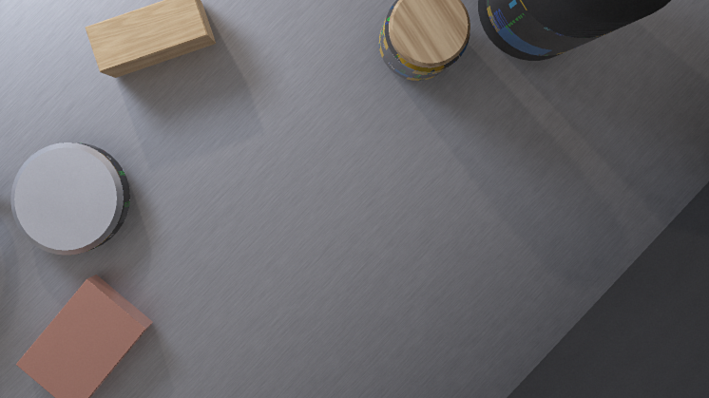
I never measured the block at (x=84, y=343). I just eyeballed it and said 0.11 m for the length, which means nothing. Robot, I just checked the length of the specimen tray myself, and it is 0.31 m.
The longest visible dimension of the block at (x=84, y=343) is 0.09 m.
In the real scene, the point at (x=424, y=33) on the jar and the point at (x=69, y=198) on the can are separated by 0.29 m, point to point.
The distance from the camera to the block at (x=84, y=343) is 0.75 m.
